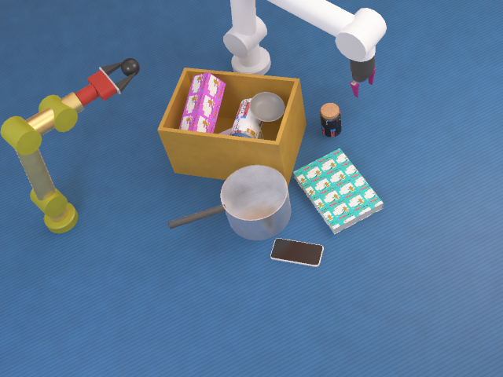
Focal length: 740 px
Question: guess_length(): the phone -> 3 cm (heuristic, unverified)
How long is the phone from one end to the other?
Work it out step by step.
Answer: Distance from the camera ≈ 215.2 cm
Endpoints: (273, 248), (321, 256)
Size in pixels = √((321 - 273)² + (256 - 248)²) = 49 px
Physical size = distance from the camera · size in pixels / focal length = 215.2 · 49 / 740 = 14.2 cm
